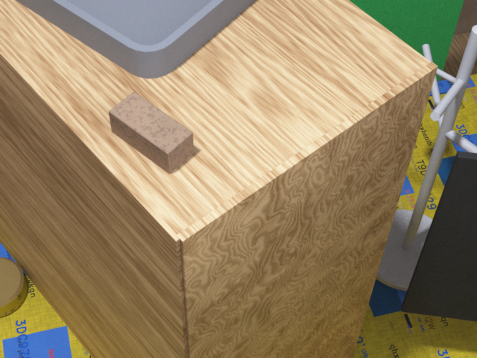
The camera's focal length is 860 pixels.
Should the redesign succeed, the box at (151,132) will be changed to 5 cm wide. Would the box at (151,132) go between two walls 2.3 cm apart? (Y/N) N
